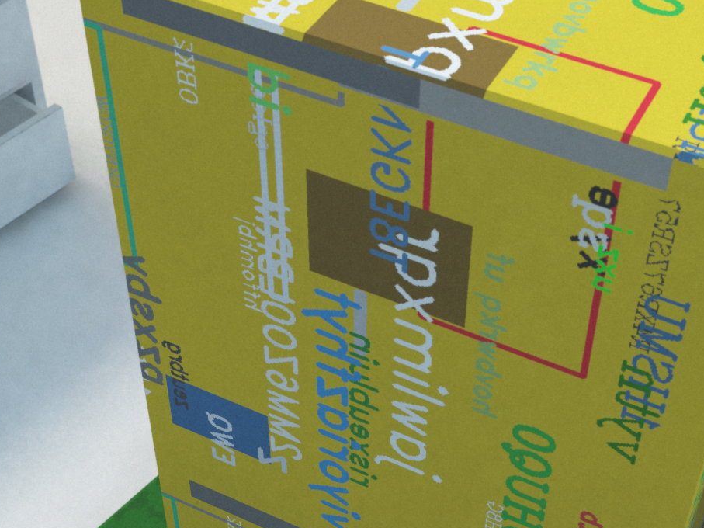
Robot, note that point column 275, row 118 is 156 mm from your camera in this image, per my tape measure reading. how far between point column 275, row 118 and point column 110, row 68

23 mm

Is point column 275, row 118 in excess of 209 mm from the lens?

nope

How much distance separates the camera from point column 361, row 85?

146 mm

